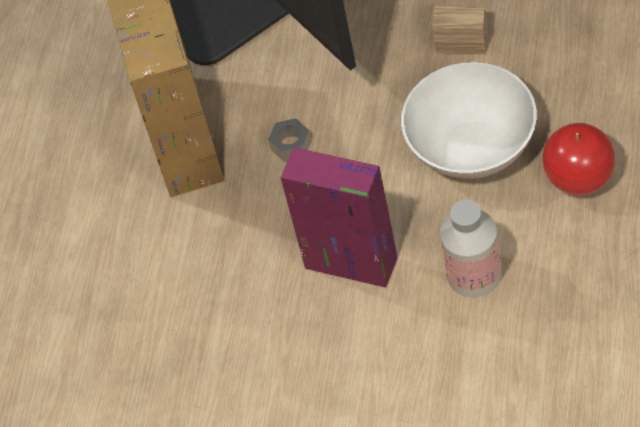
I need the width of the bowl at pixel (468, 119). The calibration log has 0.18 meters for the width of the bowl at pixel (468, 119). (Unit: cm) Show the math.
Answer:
True span = 18.0 cm (as stated)
There's nothing to calculate: the width is 18.0 cm.
